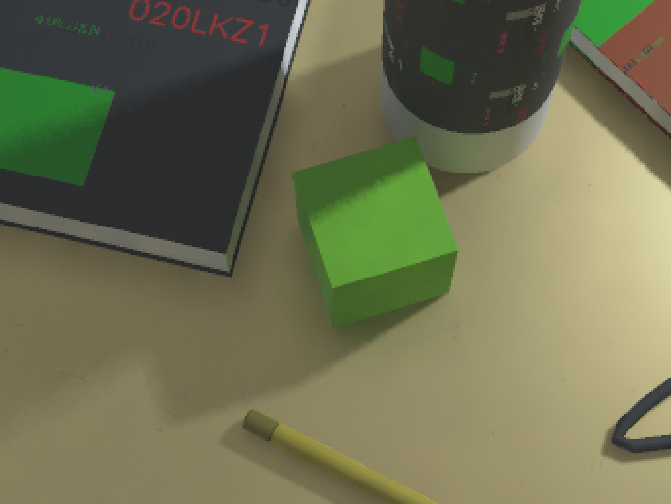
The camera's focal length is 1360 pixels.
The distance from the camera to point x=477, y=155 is 58.7 cm.
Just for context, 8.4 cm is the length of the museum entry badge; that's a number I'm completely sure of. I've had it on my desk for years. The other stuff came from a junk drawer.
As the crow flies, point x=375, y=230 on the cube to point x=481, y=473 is 11 cm.
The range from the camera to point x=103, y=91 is 58.6 cm.
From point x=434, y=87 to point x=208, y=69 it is 10.8 cm.
